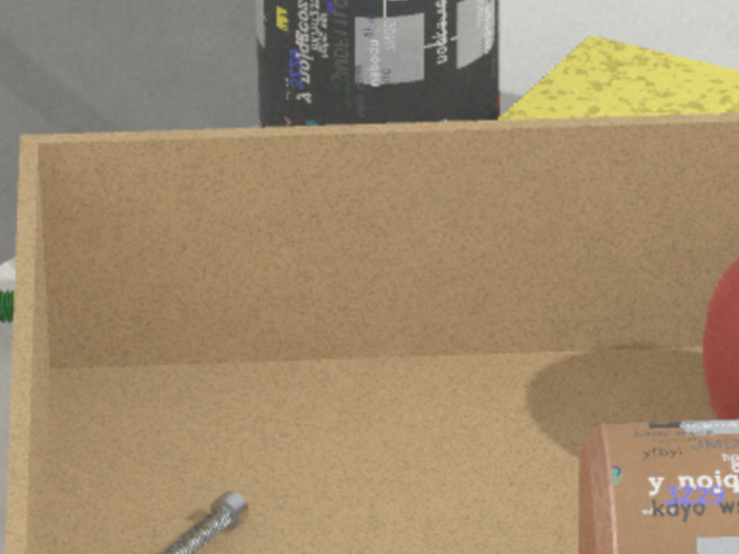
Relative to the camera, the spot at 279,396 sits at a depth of 148 centimeters.
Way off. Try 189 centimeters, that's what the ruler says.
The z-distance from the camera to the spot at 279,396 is 189 centimeters.
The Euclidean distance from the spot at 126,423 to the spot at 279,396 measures 6 centimeters.
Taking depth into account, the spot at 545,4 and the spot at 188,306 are 31 centimeters apart.
